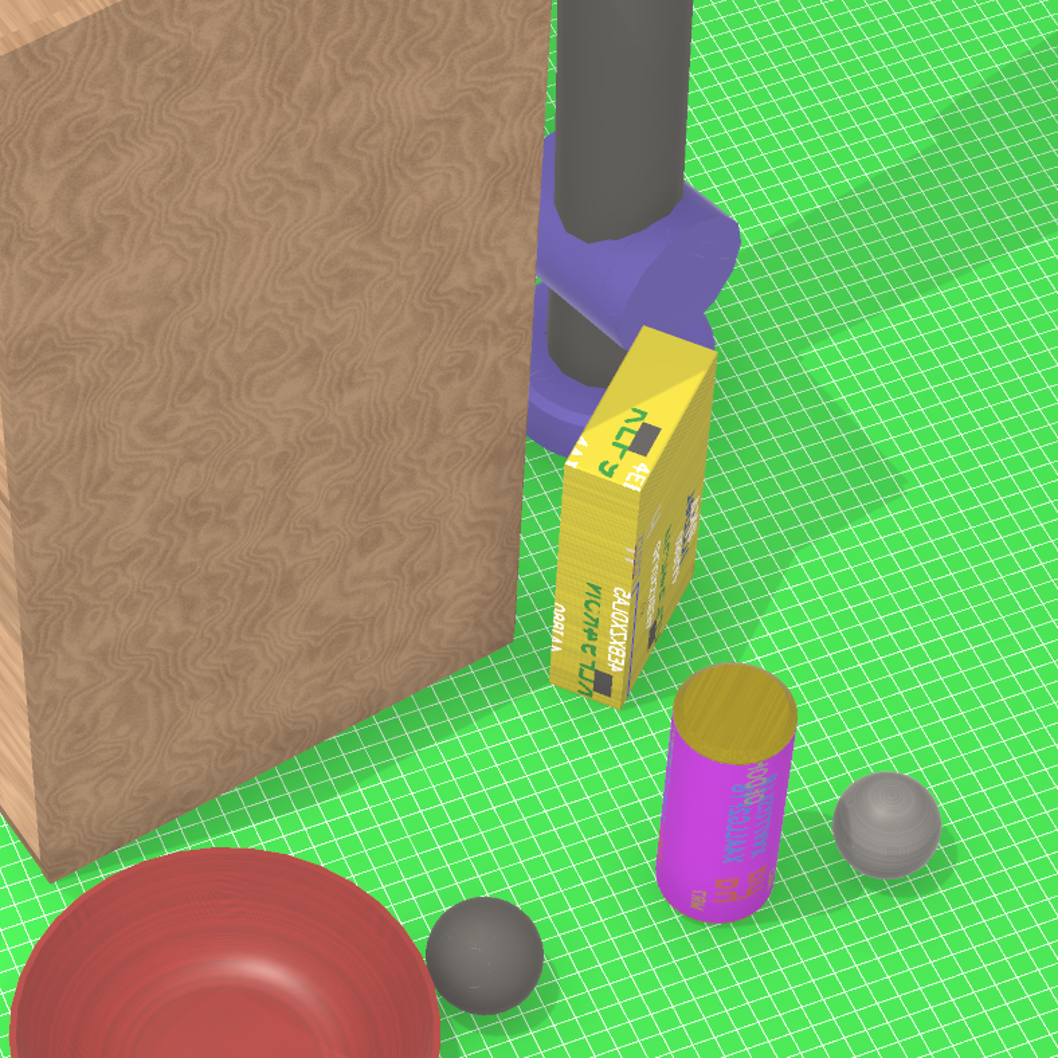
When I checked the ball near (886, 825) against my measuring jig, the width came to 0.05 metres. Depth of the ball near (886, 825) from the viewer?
approximately 2.16 metres
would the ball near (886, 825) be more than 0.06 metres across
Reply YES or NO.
NO
